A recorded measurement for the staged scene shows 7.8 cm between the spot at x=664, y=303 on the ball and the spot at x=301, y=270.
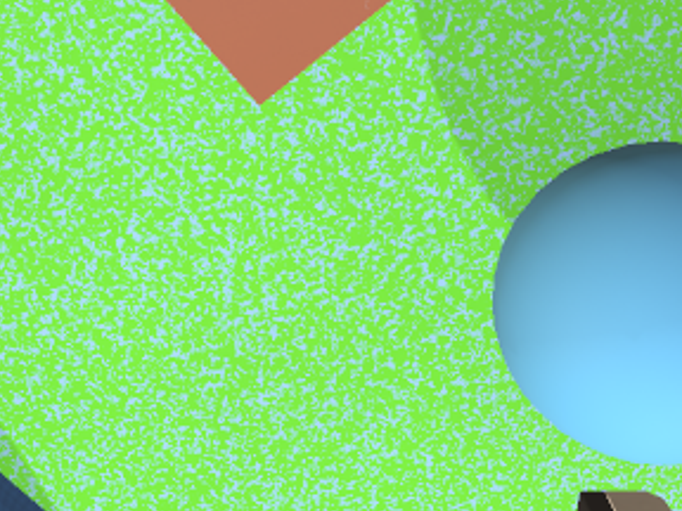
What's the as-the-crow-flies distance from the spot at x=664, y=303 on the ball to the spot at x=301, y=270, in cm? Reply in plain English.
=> Straight line: 7.8 cm.
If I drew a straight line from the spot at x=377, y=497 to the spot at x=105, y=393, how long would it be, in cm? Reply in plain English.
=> Straight line: 6.8 cm.
